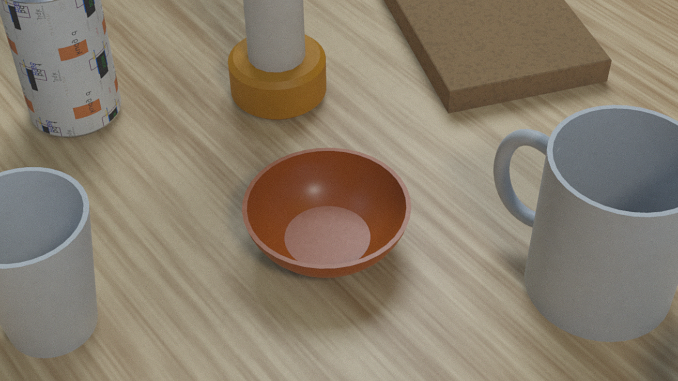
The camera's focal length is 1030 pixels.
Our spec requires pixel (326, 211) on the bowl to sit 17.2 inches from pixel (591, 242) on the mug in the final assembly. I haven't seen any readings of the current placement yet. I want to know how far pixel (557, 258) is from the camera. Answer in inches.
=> Approximately 22.9 inches.
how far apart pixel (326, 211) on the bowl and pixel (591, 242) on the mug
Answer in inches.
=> 7.5 inches
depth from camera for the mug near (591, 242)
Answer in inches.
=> Looks like 21.8 inches.
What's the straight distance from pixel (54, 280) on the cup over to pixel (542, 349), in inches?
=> Just about 11 inches.
